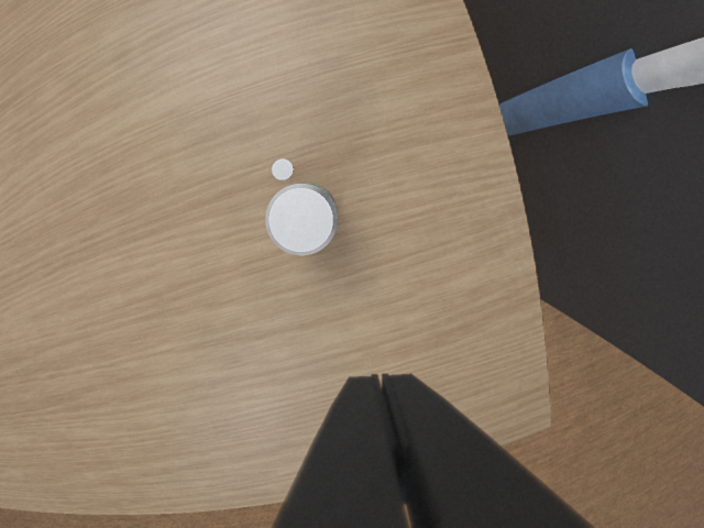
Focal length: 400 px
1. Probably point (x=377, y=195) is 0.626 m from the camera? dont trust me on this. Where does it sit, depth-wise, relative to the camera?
roughly 0.475 m
